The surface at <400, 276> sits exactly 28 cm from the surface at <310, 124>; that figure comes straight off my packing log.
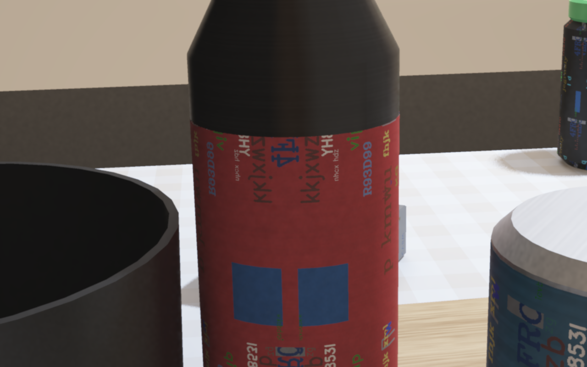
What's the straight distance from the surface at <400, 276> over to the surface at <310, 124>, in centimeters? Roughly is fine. 28
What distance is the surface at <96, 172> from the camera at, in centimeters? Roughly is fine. 42
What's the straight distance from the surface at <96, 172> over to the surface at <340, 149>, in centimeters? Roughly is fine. 13
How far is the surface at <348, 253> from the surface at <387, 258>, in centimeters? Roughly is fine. 2
